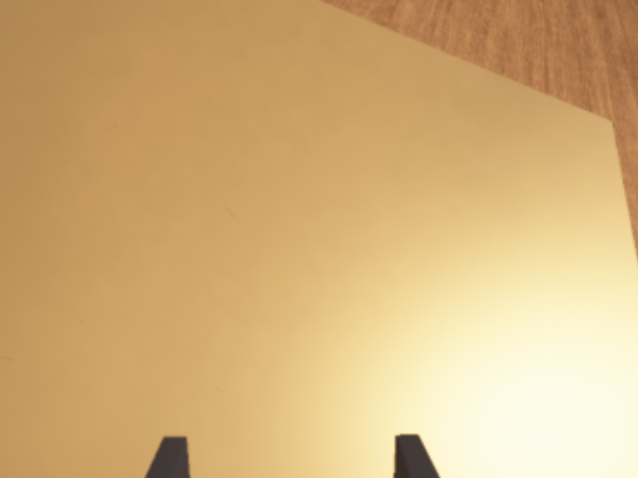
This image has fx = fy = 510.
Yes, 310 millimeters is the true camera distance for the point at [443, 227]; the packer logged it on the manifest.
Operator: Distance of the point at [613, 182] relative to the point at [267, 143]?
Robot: approximately 260 millimeters
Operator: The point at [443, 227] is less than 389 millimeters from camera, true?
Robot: yep
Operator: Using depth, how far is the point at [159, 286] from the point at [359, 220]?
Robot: approximately 120 millimeters
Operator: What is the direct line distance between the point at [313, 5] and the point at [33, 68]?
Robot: approximately 236 millimeters
